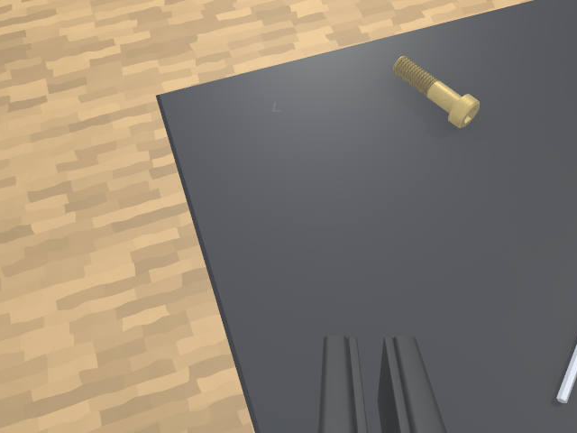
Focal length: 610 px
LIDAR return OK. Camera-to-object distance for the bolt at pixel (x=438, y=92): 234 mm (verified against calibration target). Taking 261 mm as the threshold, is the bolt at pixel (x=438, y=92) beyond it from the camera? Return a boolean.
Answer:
false
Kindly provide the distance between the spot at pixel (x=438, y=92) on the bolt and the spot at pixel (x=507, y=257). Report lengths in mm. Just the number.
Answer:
70
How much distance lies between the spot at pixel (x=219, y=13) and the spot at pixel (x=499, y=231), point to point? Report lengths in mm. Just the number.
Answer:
942
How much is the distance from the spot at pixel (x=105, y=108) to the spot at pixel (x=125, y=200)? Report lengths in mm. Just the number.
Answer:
178
